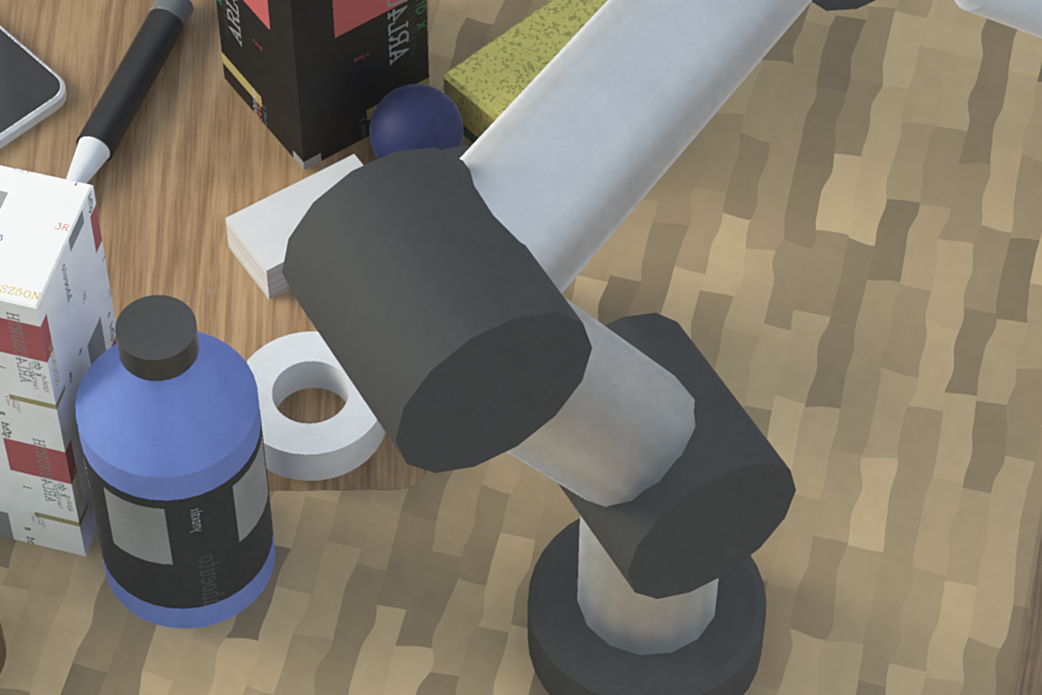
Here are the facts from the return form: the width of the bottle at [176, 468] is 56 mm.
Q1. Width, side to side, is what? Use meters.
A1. 0.056 m

